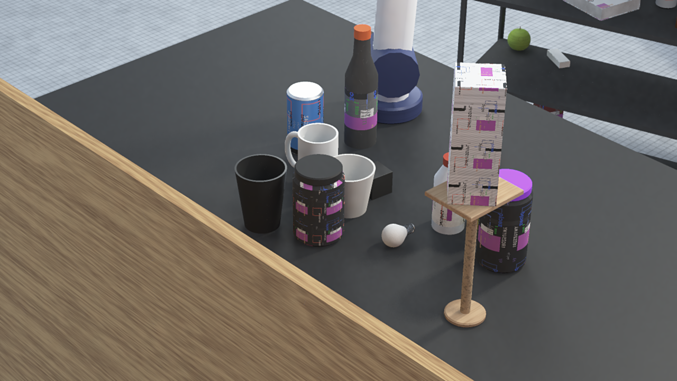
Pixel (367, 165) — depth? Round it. ~7 feet
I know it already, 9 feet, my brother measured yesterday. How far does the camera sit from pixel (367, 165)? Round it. 9 feet
